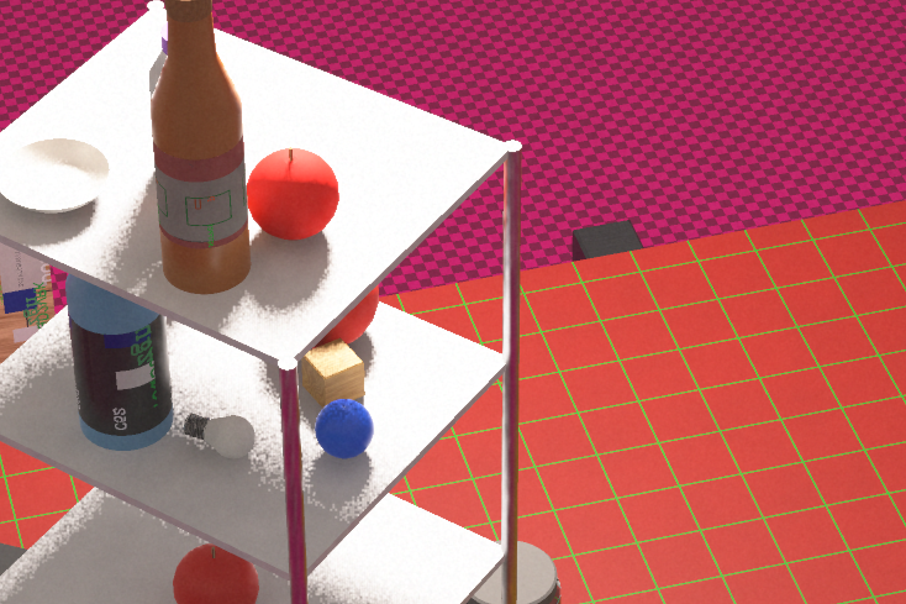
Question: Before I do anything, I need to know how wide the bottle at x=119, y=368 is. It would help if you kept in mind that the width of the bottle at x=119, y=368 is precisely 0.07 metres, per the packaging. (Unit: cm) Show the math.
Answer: Real size ≈ 7.0 cm (from the question)
So the width is 7.0 cm.
